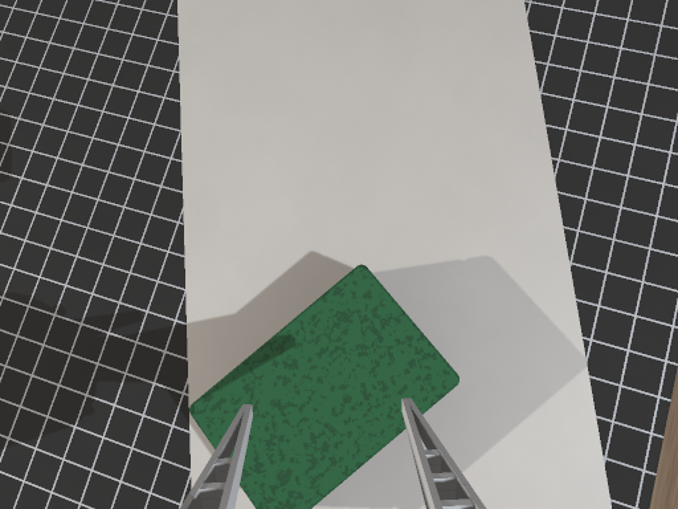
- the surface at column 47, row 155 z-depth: 28.3cm
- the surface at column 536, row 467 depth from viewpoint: 22.5cm
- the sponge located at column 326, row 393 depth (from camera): 20.7cm
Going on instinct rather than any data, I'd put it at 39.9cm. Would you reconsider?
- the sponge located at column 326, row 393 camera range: 20.7cm
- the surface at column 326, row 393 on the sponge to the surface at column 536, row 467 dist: 11.1cm
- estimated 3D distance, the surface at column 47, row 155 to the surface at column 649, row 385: 35.6cm
